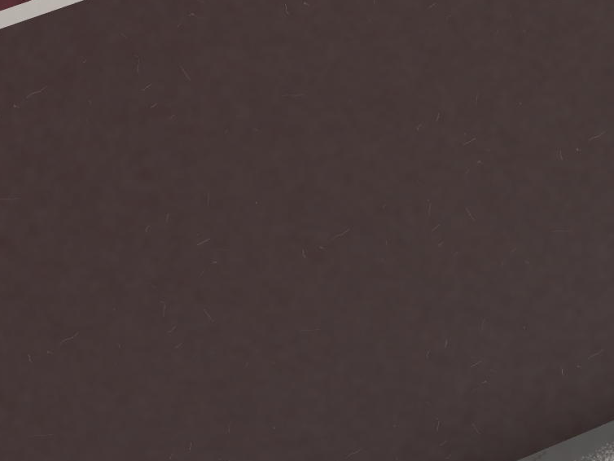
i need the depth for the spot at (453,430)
30.5 inches

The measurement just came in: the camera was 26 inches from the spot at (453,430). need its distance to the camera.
26 inches

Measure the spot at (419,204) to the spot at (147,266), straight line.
2.2 inches

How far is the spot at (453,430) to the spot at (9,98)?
5.6 inches

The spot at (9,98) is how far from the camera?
22 inches

